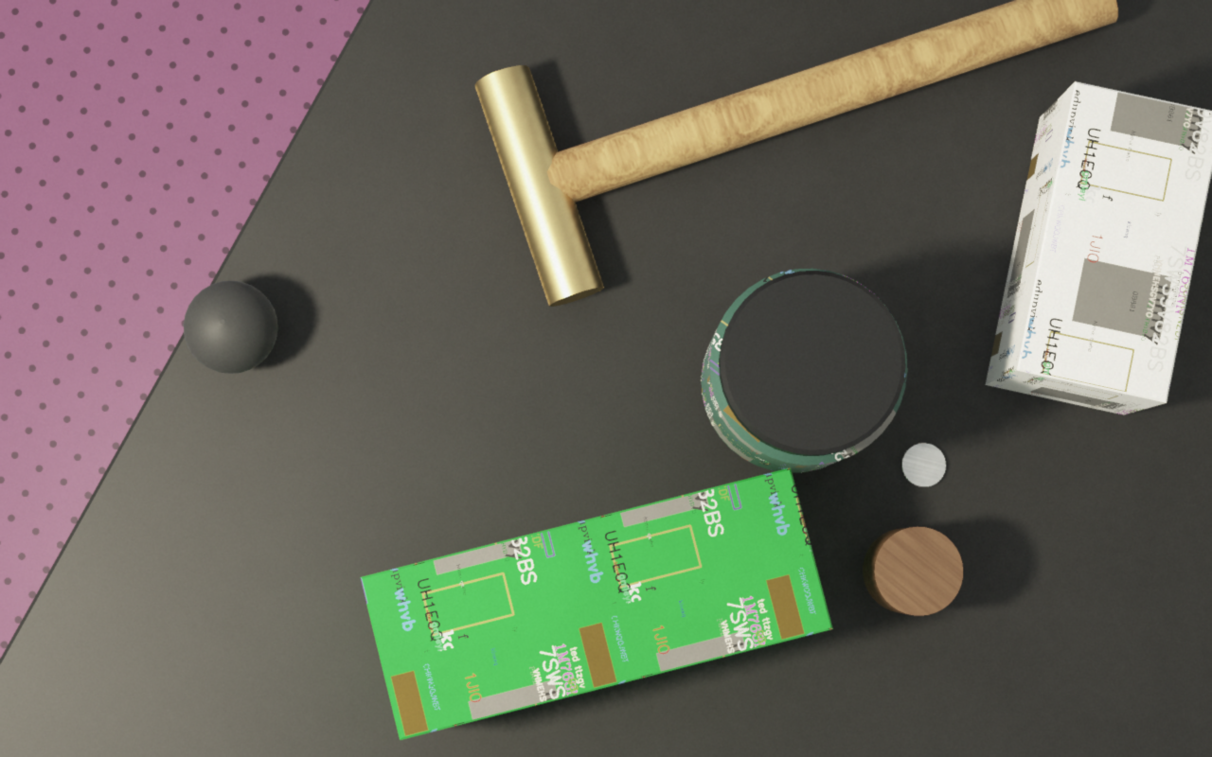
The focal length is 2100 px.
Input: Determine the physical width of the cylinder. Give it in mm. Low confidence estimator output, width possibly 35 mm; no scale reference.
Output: ~45 mm
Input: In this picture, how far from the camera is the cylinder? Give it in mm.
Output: ~935 mm
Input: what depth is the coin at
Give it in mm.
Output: ~980 mm
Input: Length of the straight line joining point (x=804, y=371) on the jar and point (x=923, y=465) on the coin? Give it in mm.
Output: ~128 mm
